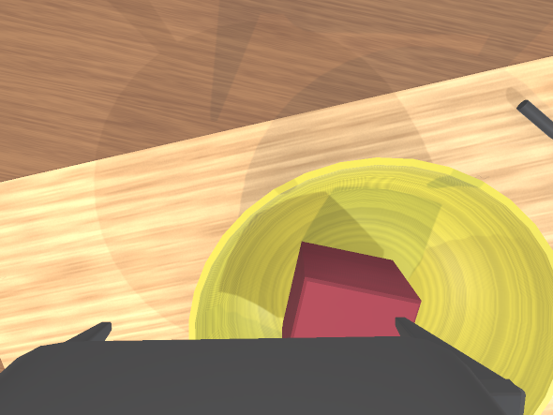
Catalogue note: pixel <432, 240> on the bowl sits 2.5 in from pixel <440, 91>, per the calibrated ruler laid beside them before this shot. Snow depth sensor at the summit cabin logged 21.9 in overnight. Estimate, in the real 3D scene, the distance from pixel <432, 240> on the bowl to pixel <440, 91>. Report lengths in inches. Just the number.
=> 2.5
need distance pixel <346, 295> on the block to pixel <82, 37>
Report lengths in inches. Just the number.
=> 5.9
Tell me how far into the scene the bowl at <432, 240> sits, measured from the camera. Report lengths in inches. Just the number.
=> 6.8
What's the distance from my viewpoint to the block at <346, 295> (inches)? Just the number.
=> 5.4
